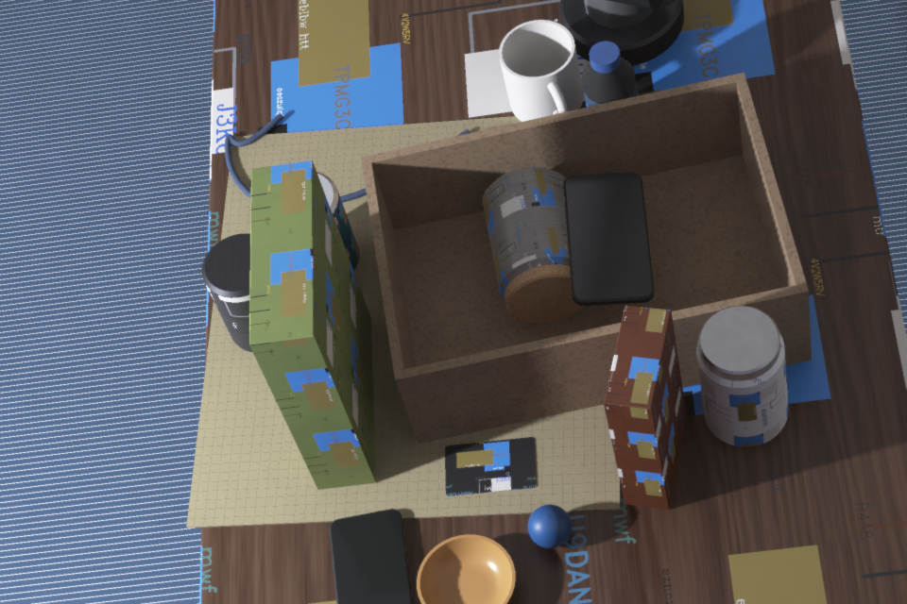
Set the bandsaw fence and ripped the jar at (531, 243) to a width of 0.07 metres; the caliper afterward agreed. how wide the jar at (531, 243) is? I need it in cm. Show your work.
Actual size = 7.0 cm (as stated)
So the width is 7.0 cm.
